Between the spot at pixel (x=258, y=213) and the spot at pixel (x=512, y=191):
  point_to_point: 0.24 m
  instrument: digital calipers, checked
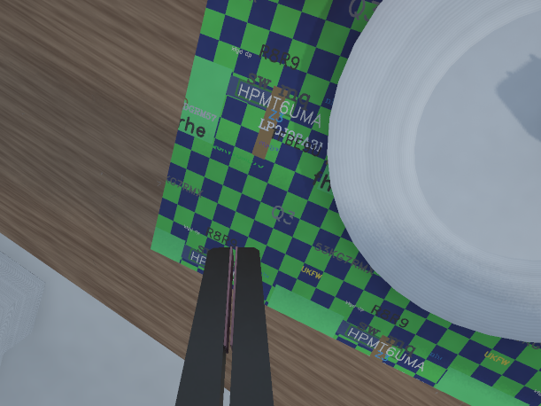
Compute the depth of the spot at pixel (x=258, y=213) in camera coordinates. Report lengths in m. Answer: 0.388
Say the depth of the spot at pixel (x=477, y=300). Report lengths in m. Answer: 0.334
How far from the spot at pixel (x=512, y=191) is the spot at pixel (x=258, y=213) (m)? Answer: 0.24
